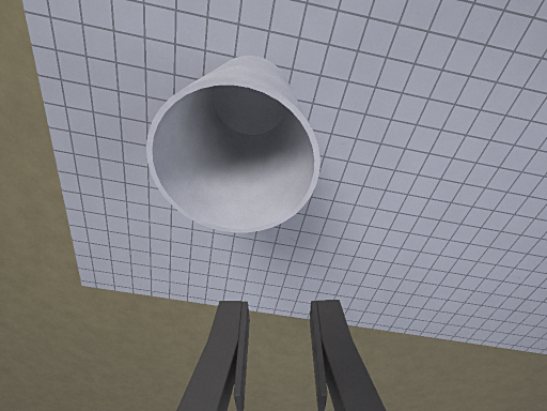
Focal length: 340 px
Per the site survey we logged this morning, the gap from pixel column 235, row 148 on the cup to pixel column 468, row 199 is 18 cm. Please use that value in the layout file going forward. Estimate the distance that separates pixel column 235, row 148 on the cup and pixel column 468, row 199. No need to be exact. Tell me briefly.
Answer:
From what you told me, 18 cm.
